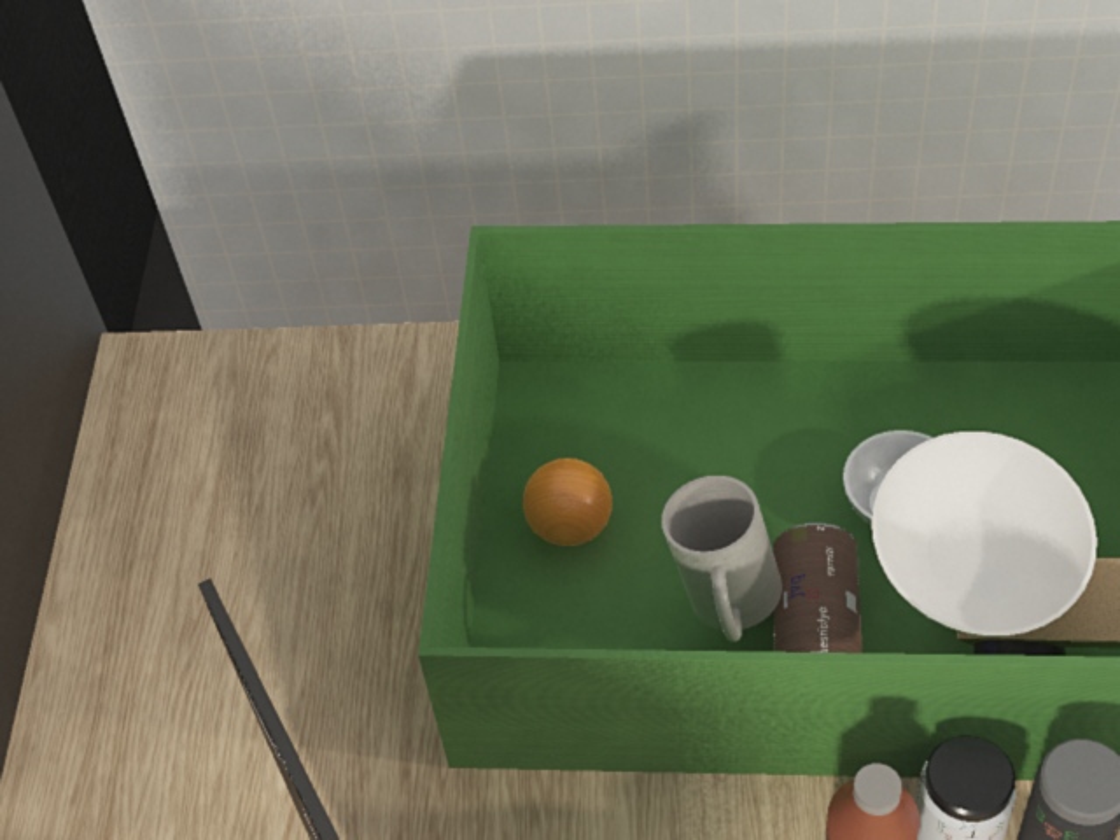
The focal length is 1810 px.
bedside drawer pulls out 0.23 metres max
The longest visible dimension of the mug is 0.12 metres.
